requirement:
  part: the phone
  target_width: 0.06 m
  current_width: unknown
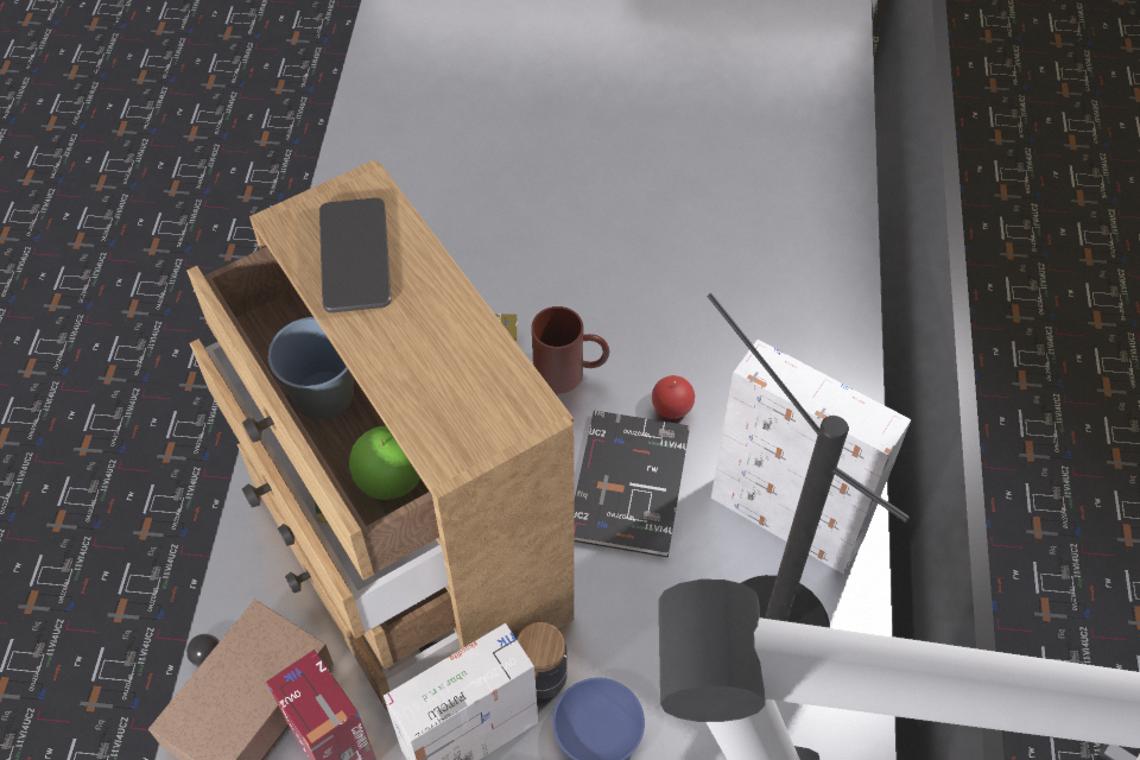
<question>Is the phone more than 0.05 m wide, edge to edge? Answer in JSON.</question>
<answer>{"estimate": true}</answer>
